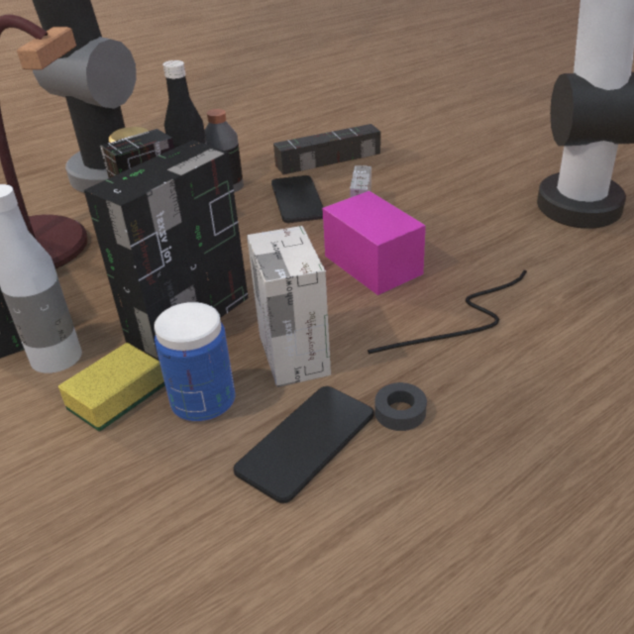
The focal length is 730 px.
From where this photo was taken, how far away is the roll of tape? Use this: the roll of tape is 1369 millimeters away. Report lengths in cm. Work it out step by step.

Distance from the camera = 136.9 cm (given)
Answer: 136.9 cm
